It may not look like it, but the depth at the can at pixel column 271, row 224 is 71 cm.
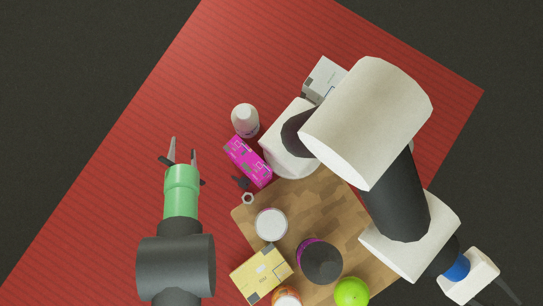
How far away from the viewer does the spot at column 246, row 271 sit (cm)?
76 cm
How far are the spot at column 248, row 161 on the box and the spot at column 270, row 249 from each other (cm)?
18 cm
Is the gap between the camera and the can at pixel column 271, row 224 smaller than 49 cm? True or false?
false
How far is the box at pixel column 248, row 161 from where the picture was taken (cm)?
67 cm
